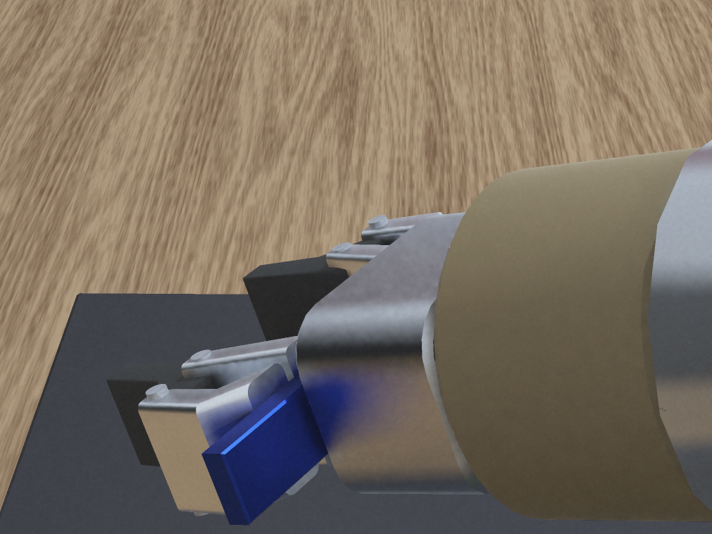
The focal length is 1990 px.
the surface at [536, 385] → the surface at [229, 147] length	2661 mm
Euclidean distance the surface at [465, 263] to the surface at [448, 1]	3354 mm
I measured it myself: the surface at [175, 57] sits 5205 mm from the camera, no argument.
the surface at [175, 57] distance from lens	5205 mm
